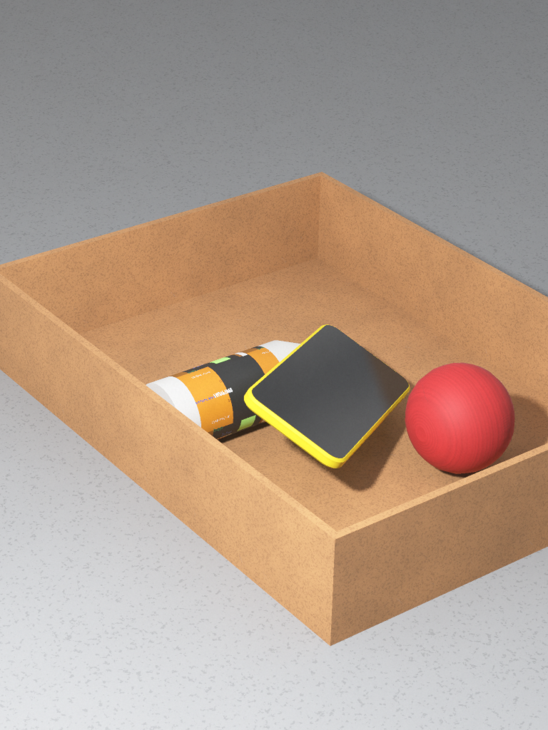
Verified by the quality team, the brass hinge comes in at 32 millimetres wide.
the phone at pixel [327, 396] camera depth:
1211 millimetres
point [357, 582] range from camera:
1066 millimetres
